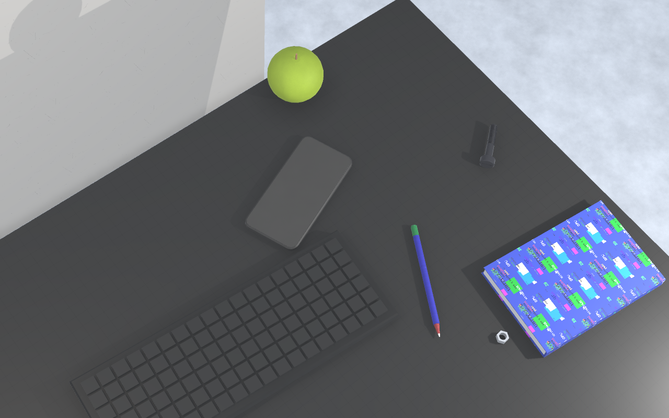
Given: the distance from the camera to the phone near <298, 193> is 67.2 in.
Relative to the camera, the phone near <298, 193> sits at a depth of 67.2 in.
